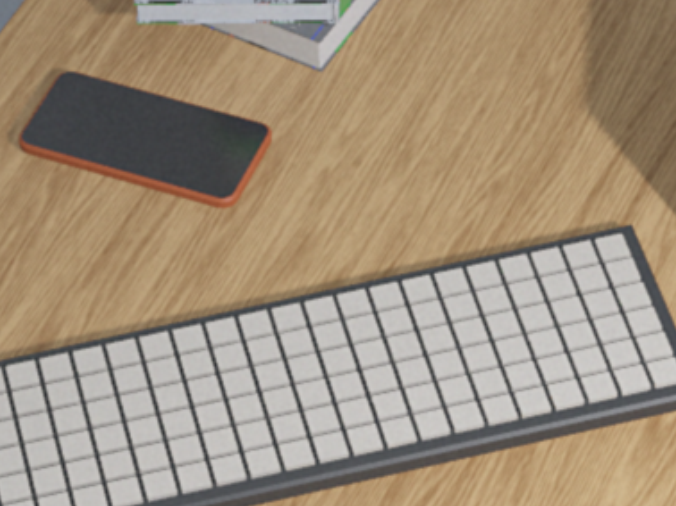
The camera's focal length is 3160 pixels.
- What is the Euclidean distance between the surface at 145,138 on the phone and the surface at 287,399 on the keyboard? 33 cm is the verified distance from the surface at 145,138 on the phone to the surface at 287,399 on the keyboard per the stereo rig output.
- 33 cm
